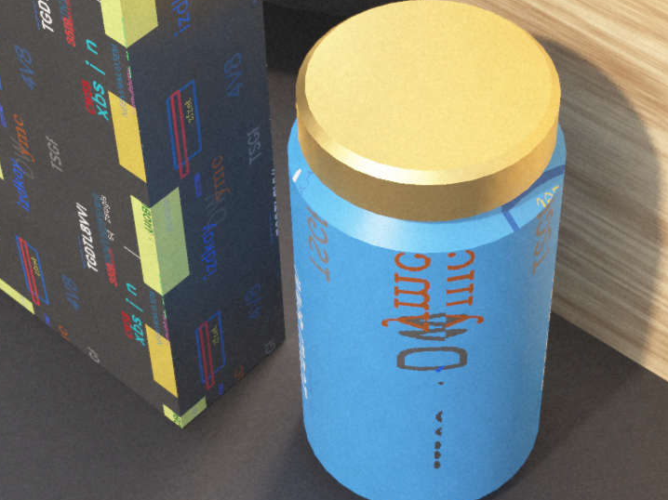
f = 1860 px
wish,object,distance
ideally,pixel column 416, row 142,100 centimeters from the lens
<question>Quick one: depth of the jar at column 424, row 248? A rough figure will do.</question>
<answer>38 centimeters.</answer>
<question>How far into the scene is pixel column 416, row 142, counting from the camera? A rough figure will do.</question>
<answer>38 centimeters.</answer>
